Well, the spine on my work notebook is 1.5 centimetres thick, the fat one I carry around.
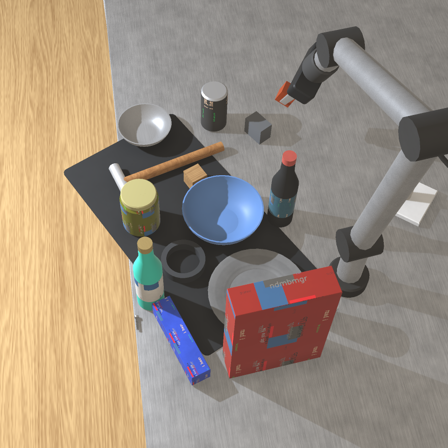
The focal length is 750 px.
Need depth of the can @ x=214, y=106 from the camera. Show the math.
True size ≈ 6.4 cm
Endpoints: (201, 106), (227, 106)
Size in the image = 227 − 201 = 26 px
Distance from the camera = focal length × true size / size in the image = 750 × 6.4 / 26 = 184.6 cm
